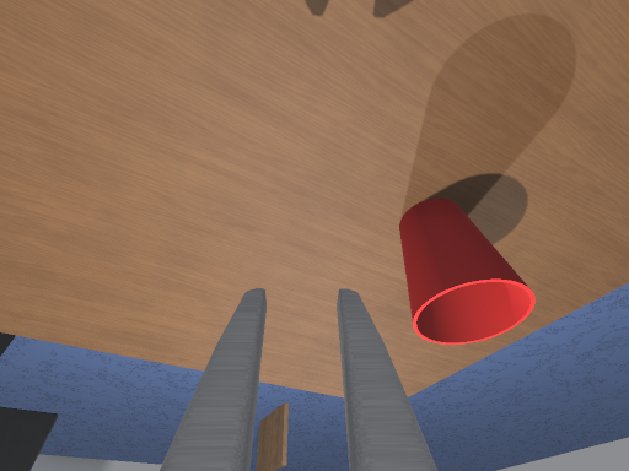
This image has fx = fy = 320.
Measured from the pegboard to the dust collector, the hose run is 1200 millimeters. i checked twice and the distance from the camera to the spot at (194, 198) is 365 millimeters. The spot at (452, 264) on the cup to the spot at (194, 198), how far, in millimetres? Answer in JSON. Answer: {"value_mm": 284}
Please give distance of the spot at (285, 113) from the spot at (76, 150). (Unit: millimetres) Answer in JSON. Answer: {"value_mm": 217}
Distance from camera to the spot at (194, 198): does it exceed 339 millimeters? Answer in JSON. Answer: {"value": true}
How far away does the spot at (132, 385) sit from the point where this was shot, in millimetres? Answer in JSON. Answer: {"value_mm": 2609}
